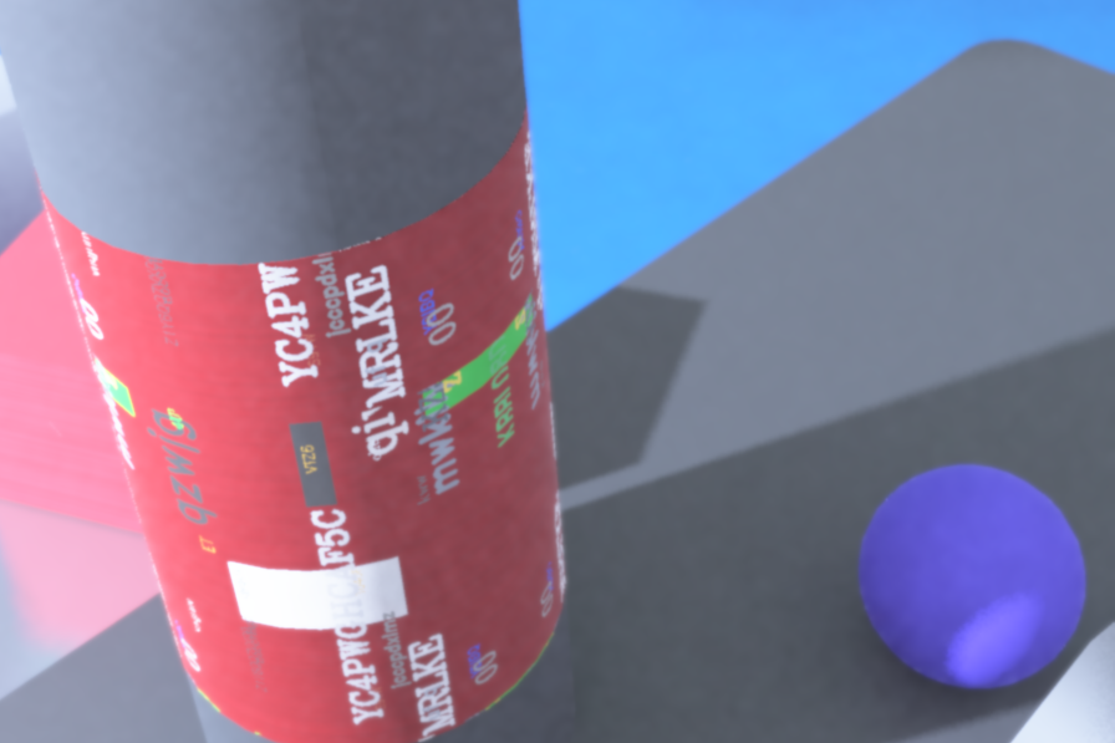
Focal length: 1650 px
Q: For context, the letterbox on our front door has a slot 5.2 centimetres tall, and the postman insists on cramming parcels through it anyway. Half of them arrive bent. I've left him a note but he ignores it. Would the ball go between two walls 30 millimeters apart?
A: No
